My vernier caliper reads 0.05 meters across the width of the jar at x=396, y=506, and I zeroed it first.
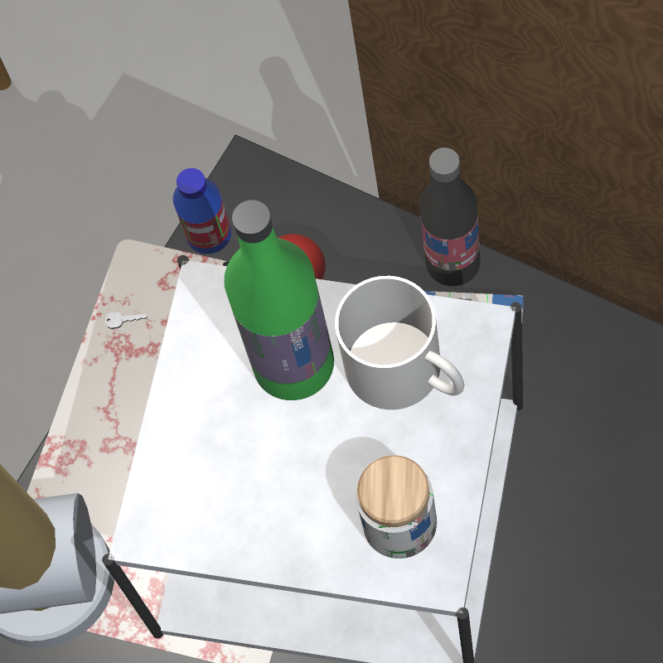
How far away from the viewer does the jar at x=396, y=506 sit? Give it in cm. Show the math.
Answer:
Actual size: about 5.0 cm (given)
Endpoints: (359, 516), (433, 497)
Apparent size = sqrt((433 - 359)^2 + (516 - 497)^2) = 76 px
Focal length: about 1980 px
Depth = focal length * actual size / apparent size = 1980 * 5.0 / 76 = 130.3 cm
